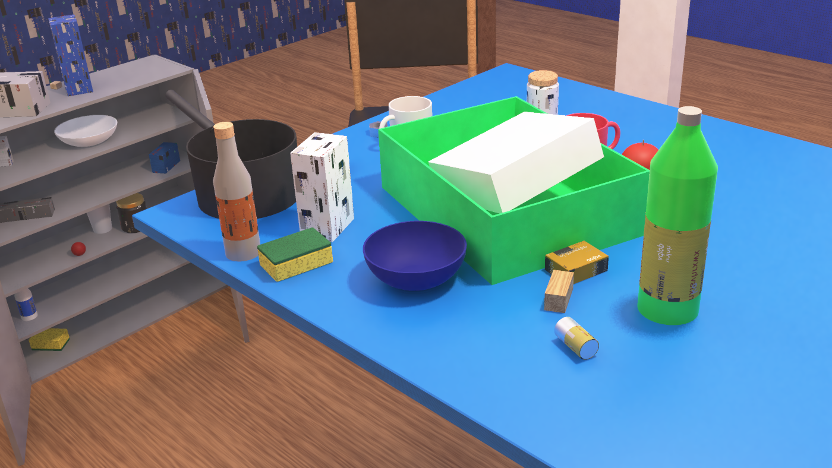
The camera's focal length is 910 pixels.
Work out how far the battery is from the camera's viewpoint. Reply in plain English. 1.24 metres, roughly.
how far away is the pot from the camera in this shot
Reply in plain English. Roughly 1.77 metres.
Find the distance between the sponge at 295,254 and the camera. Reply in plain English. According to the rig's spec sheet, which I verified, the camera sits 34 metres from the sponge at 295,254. Roughly 1.45 metres. The 34 metres figure must have the wrong number or unit.
